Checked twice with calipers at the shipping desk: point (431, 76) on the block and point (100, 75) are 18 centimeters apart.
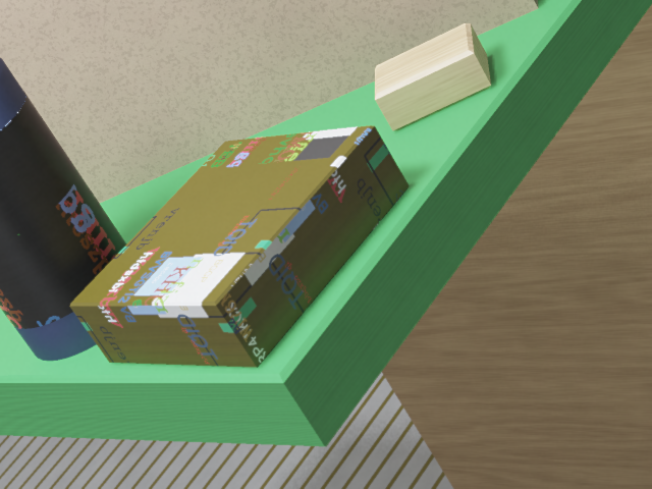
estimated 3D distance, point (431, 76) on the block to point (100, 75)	18 centimeters
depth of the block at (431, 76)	78 centimeters
